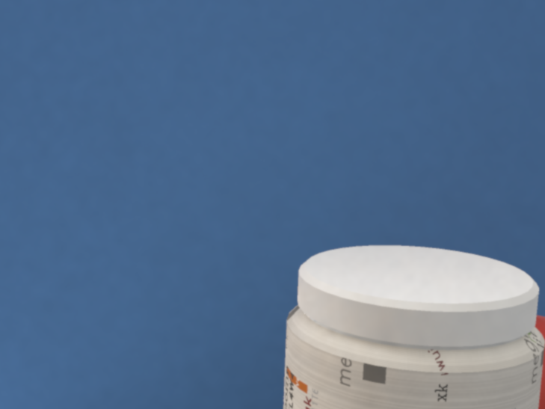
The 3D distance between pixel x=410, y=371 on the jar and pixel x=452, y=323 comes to 0.8 in.
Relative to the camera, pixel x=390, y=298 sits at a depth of 10.6 in.
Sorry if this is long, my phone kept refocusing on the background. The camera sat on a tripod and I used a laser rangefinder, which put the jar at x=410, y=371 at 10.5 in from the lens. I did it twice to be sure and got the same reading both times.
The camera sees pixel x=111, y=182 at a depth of 14.6 in.
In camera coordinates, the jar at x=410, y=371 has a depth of 10.5 in.
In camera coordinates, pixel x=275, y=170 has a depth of 15.8 in.
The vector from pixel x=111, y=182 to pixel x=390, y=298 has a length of 5.9 in.
